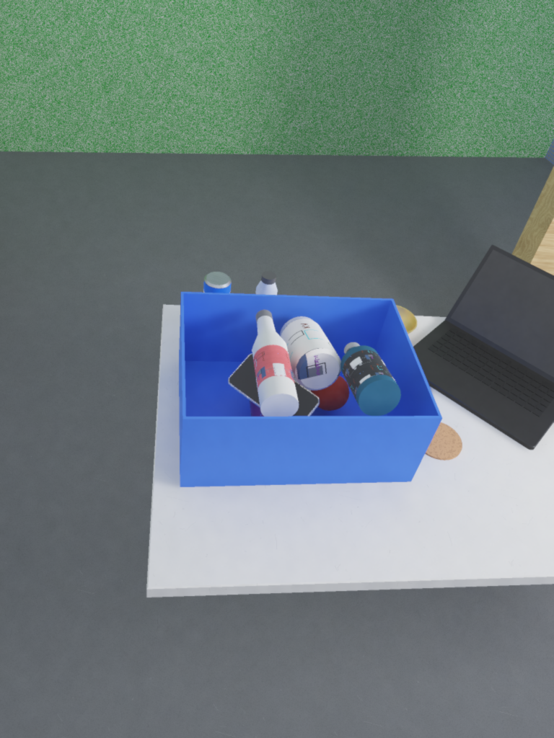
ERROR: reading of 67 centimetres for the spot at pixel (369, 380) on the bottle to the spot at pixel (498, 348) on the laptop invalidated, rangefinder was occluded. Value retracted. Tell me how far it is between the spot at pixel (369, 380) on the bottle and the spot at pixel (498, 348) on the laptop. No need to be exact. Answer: That's roughly 54 centimetres.
